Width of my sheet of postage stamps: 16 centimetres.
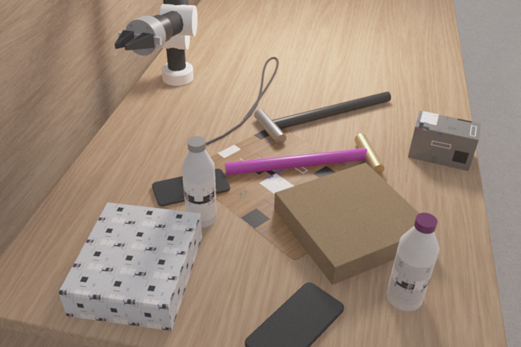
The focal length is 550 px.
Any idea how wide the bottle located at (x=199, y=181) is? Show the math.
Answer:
Distance ≈ 93.3 cm
Edge pixels: (183, 183), (215, 180)
Span in pixels = sqrt((215 - 183)^2 + (183 - 180)^2) = 32 px
Actual span = distance * span in pixels / focal length = 93.3 * 32 / 550 = 5.4 cm
